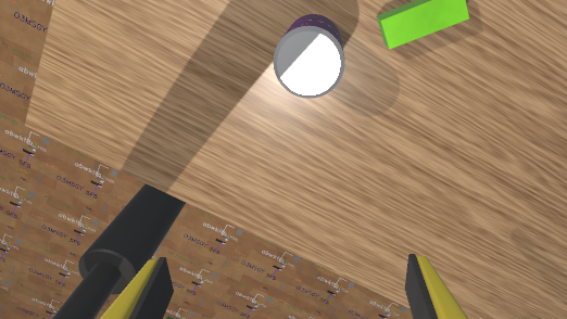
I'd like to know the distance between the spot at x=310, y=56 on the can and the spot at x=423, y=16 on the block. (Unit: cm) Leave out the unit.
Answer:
13.8
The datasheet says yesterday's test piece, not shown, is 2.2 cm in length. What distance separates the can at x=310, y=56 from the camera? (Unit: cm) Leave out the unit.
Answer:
36.9
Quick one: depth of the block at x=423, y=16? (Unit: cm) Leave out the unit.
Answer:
41.2
